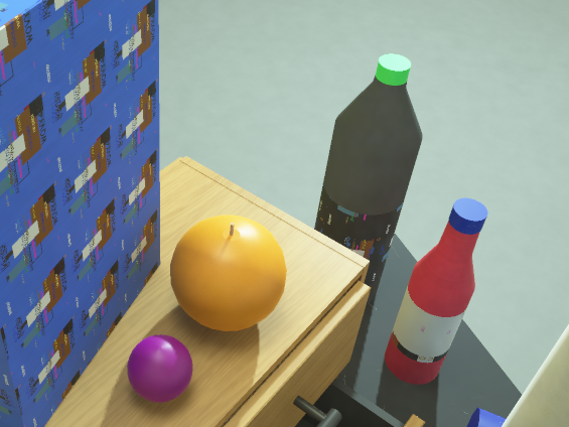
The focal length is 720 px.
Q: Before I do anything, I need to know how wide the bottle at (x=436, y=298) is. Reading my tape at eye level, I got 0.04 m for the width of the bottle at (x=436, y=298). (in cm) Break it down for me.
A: Physical size ~ 4.0 cm (from the question)
No estimate is needed, so the answer is 4.0 cm.
